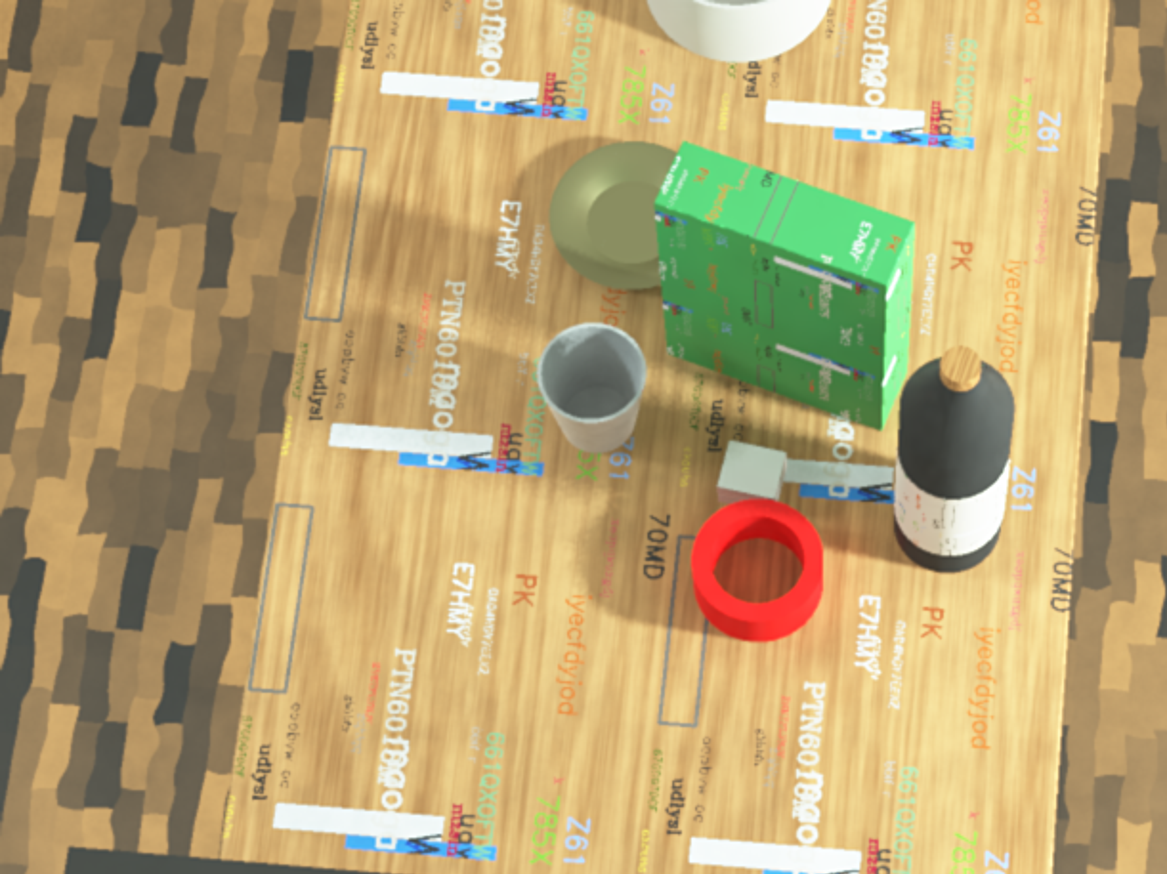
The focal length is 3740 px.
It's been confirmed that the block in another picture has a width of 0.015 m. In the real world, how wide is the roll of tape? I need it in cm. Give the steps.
Distance: about 299.1 cm
Edges: (692, 570), (822, 570)
Apparent span = 822 - 692 = 130 px
Real span = distance * apparent span / focal length = 299.1 * 130 / 3740 = 10.4 cm
